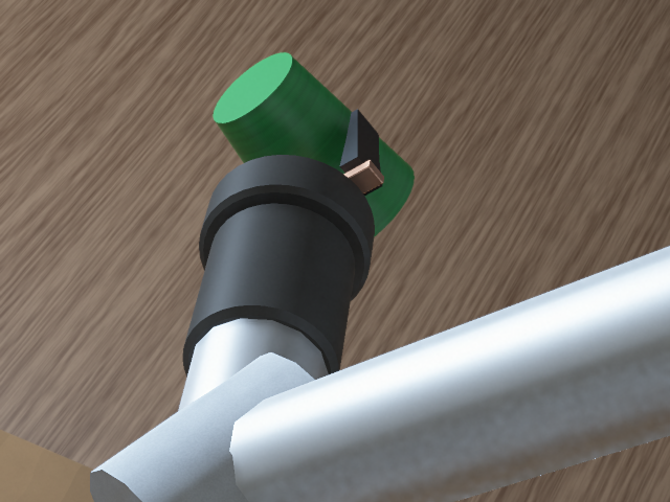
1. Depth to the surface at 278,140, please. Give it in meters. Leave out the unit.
0.766
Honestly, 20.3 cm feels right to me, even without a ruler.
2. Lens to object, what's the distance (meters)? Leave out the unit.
0.766
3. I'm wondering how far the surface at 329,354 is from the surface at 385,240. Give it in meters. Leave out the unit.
1.87
